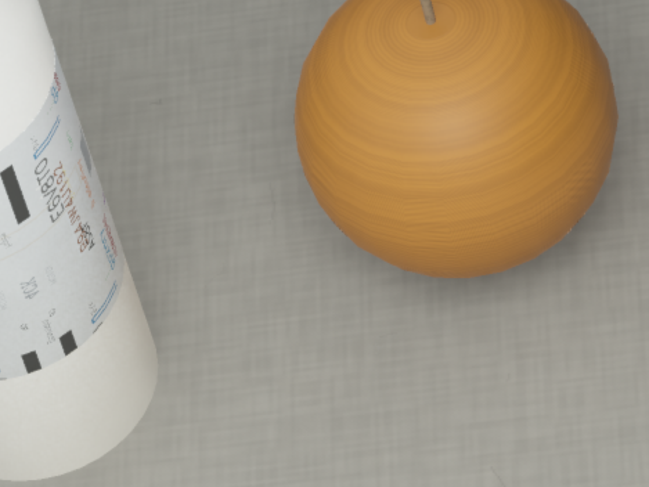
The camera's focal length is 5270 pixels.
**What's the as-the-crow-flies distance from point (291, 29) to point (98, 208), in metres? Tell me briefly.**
Going straight from point (291, 29) to point (98, 208) covers 0.13 metres.

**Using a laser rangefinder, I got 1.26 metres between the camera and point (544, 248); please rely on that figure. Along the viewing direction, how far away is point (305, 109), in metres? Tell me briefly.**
The range from the camera to point (305, 109) is 1.25 metres.

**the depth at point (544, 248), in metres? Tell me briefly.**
The scene depth at point (544, 248) is 1.26 metres.

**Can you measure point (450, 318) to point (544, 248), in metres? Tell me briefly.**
As the crow flies, point (450, 318) to point (544, 248) is 0.03 metres.

